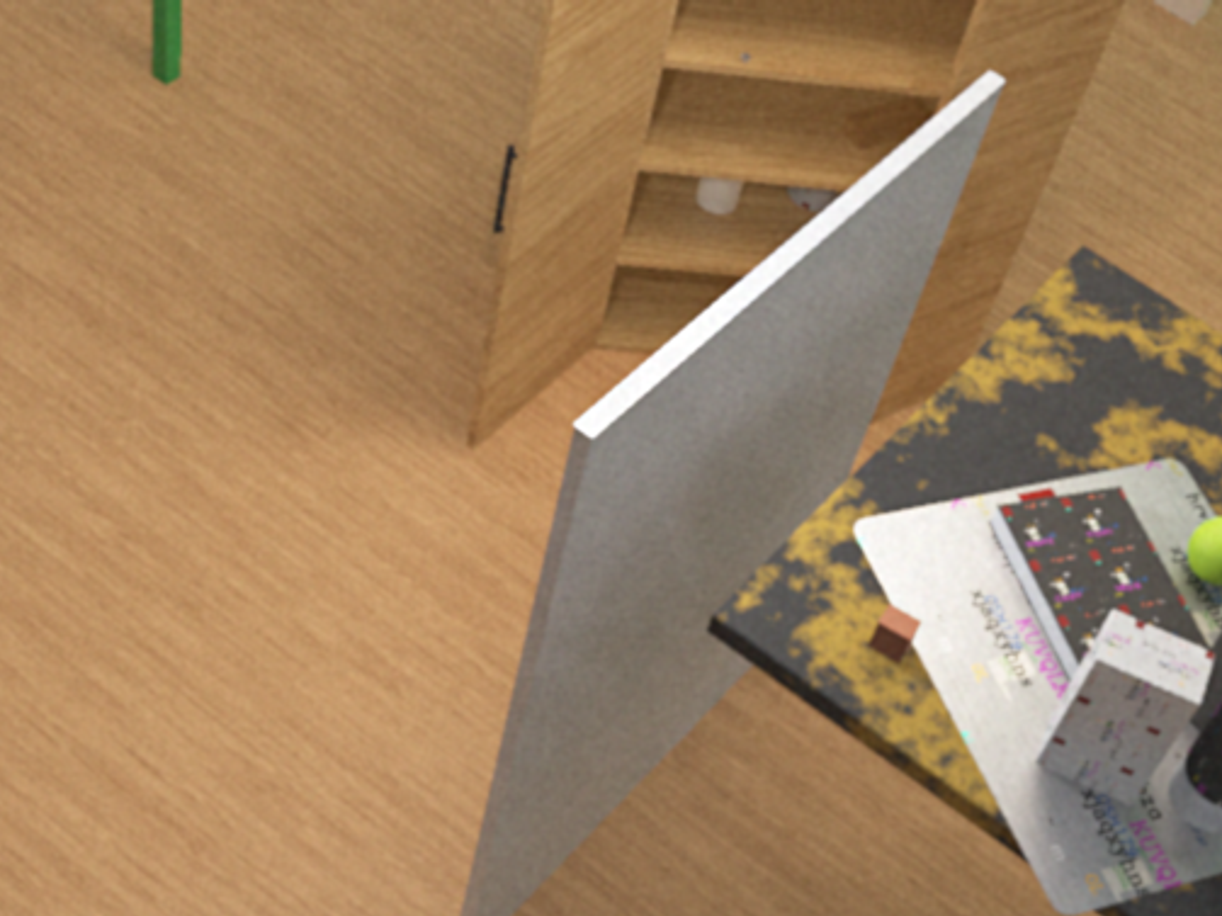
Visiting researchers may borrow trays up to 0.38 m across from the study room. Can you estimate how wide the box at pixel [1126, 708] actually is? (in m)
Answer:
0.1
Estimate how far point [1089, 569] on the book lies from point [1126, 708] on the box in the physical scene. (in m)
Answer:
0.25
